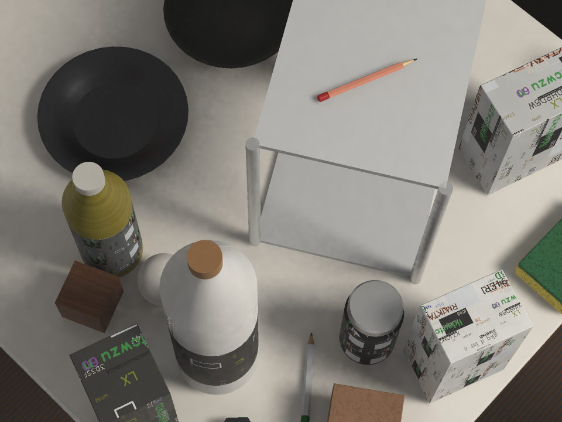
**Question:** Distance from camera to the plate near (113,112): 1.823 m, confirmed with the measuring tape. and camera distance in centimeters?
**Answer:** 182.3 cm

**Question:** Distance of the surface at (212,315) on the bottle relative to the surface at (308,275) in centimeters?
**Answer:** around 37 cm

